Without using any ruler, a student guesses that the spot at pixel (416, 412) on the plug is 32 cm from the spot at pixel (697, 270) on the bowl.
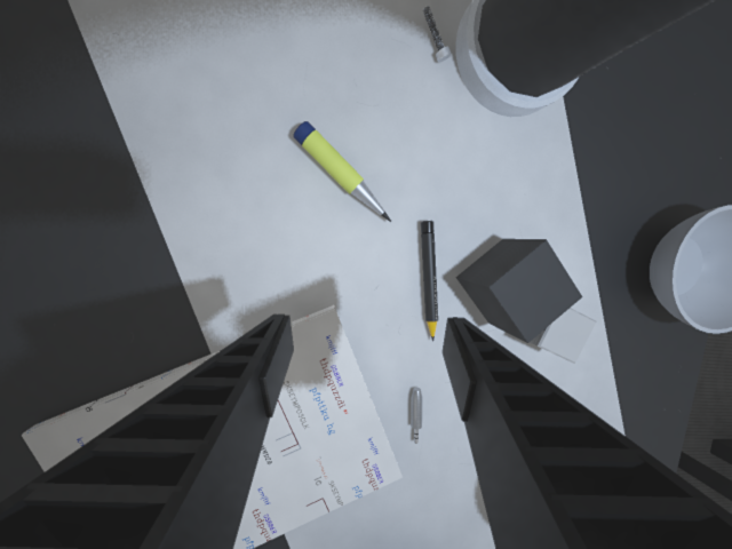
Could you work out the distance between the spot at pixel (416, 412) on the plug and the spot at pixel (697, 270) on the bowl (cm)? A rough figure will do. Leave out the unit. 27
